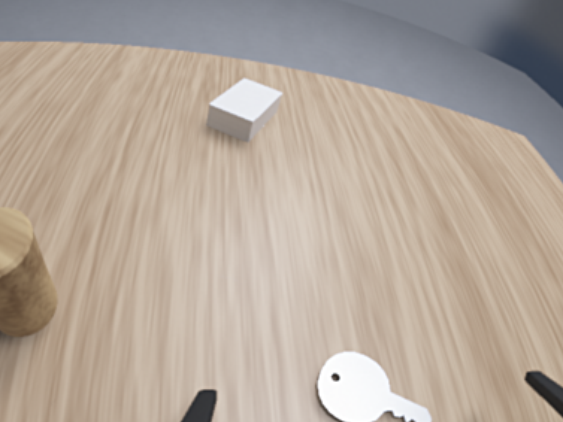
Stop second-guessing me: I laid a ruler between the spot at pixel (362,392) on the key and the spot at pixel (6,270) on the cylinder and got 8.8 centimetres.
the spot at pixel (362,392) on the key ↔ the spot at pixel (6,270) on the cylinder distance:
8.8 centimetres
